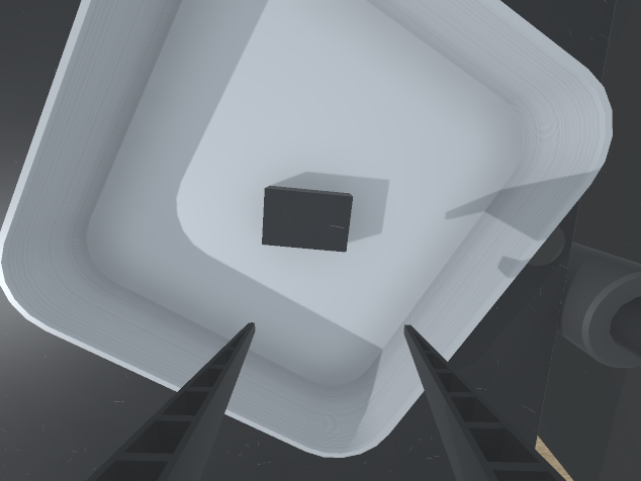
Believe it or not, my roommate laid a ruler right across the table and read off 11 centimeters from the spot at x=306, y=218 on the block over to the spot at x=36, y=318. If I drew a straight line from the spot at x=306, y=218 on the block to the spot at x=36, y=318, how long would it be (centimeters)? 11 cm
